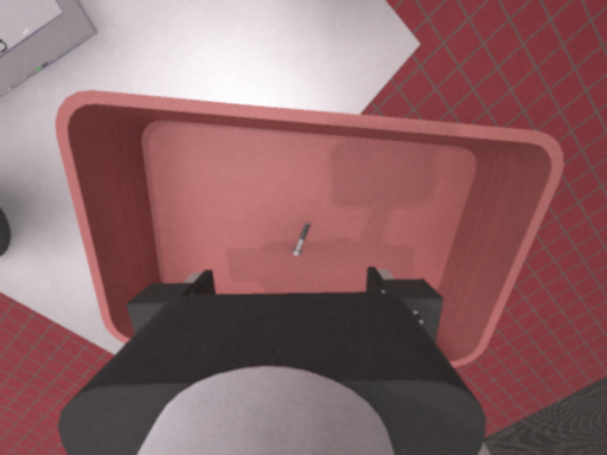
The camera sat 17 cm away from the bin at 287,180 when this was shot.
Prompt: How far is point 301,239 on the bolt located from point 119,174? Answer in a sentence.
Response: It comes to 13 cm.

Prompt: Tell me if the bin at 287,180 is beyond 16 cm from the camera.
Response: Yep

